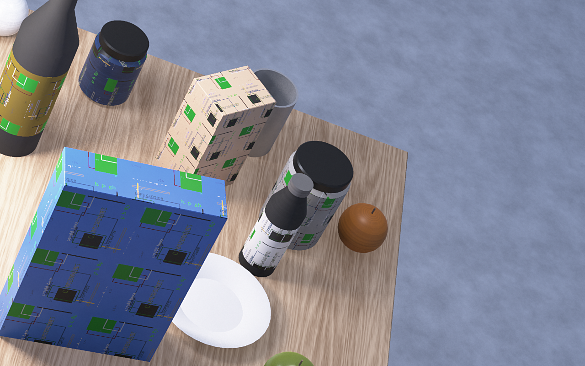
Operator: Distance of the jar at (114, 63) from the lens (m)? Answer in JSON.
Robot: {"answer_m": 2.5}
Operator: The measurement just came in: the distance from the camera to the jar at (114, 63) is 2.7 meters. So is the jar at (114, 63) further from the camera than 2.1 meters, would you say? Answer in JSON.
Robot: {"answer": true}
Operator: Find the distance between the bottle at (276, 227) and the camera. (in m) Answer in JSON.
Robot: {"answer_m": 2.6}
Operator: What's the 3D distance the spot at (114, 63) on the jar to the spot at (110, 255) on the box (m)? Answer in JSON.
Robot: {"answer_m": 0.5}
